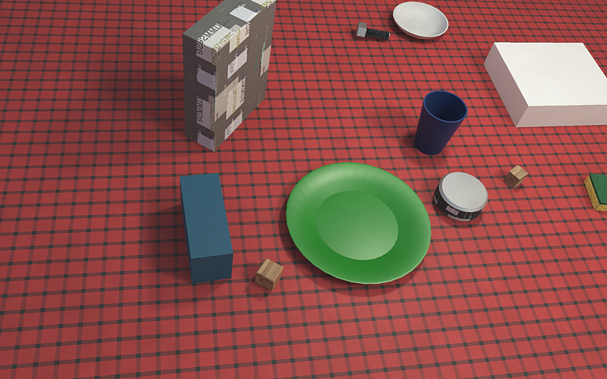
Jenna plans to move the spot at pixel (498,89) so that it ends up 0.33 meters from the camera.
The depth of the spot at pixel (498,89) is 1.211 meters.
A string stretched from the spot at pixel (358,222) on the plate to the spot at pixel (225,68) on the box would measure 0.322 meters.
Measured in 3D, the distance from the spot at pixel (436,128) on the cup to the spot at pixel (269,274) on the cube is 0.395 meters.
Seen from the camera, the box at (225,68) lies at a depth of 0.899 meters.
